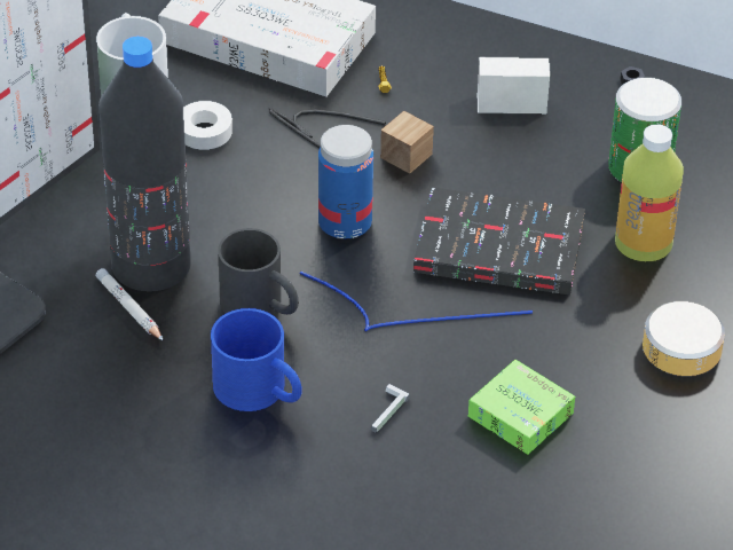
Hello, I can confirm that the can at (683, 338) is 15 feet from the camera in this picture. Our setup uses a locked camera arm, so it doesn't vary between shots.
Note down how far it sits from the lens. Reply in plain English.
Measured from the camera, the can at (683, 338) is 15 feet away.
